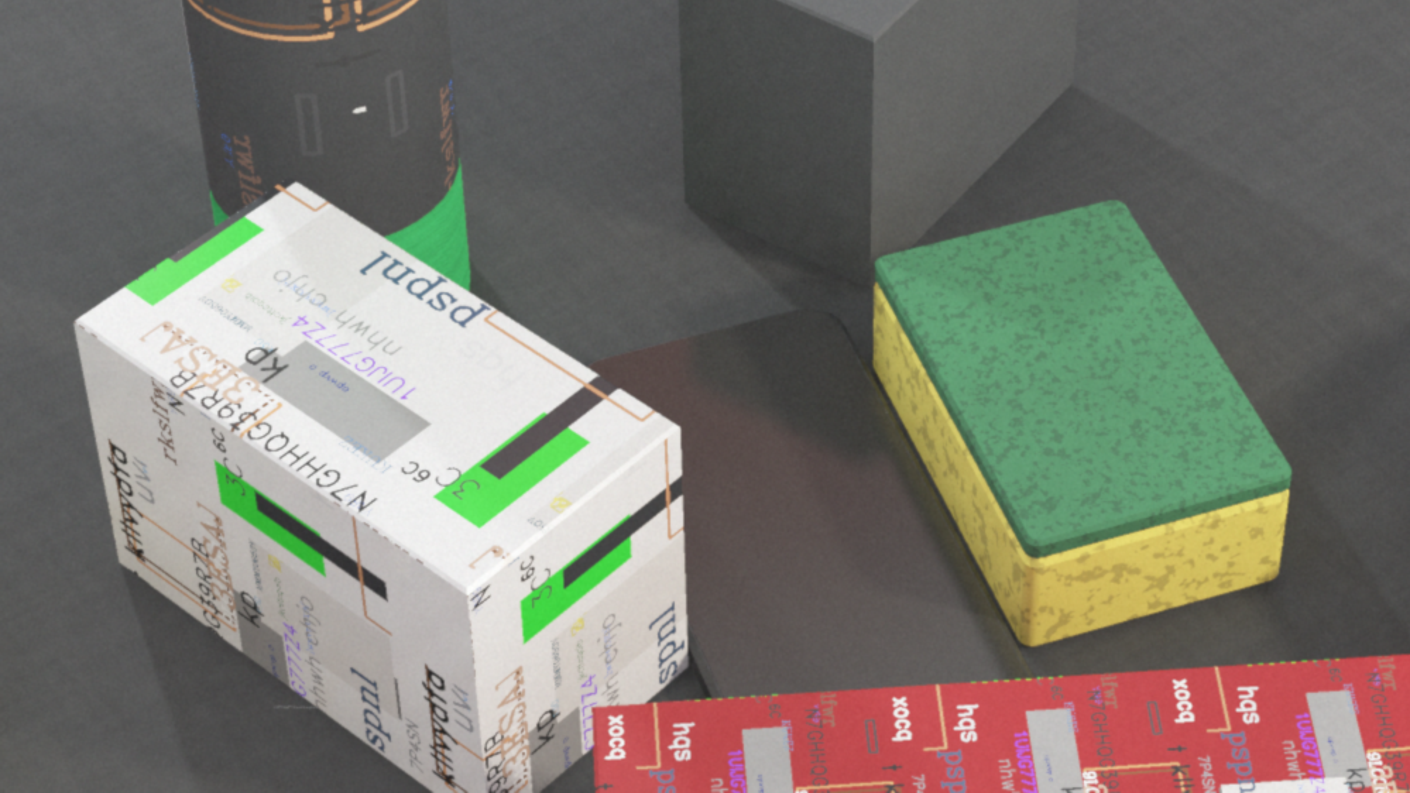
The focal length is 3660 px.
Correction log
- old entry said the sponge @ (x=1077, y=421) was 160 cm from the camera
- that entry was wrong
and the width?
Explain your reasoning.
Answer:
Distance from the camera ≈ 84.4 cm
Edges: (939, 490), (1212, 345)
Size in the image = √((1212 - 939)² + (490 - 345)²) = 309 px
Physical size = distance from the camera · size in the image / focal length = 84.4 · 309 / 3660 = 7.1 cm
